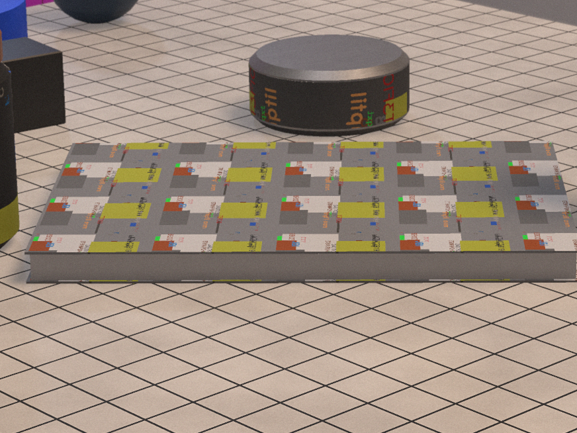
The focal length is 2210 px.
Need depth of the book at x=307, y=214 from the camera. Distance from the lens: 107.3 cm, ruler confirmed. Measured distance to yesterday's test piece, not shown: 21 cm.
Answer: 107.3 cm
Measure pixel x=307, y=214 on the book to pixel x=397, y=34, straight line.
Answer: 42.4 cm
